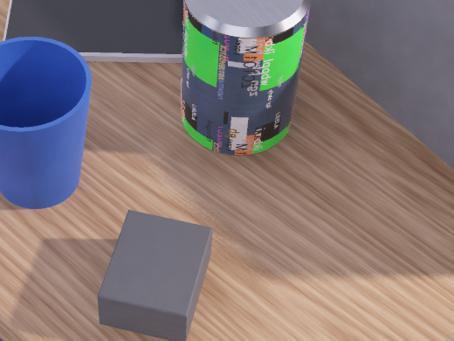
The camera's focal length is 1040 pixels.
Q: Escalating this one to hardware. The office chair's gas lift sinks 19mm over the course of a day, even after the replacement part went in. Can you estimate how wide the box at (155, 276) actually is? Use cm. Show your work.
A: Depth ≈ 58.2 cm
Opposite edges: (109, 264), (201, 287)
Size in pixels = √((201 - 109)² + (287 - 264)²) = 95 px
Actual size = depth × size in pixels / focal length = 58.2 × 95 / 1040 = 5.3 cm
